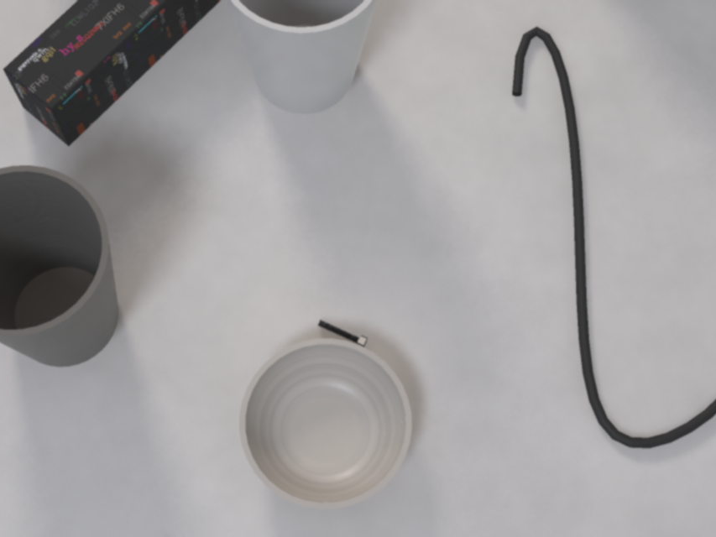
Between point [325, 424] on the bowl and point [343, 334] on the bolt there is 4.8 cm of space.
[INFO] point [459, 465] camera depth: 60.6 cm
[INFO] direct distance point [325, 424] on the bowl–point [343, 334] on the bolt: 4.8 cm
